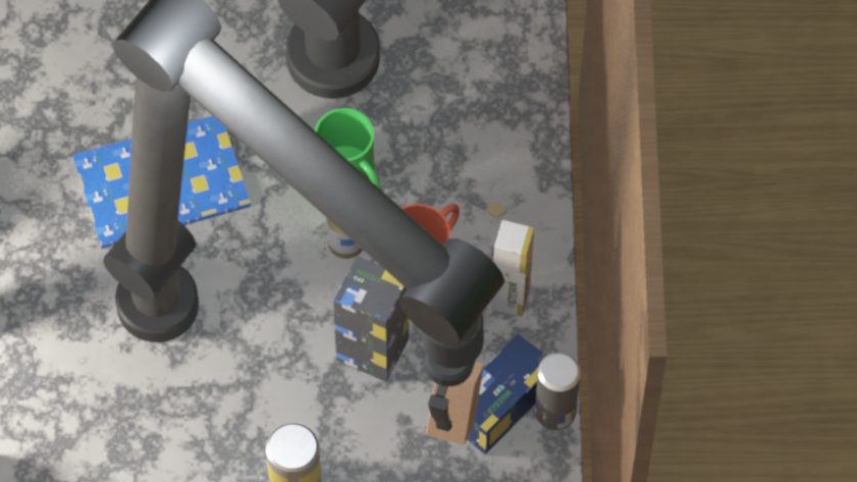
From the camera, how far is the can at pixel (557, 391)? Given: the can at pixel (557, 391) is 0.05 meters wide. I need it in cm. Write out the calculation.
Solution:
Physical size ≈ 5.0 cm (as stated)
Edge pixels: (537, 389), (578, 393)
Apparent size = √((578 − 537)² + (393 − 389)²) = 41 px
Focal length ≈ 3530 px
Depth = focal length × physical size ÷ apparent size = 3530 × 5.0 ÷ 41 = 430.5 cm
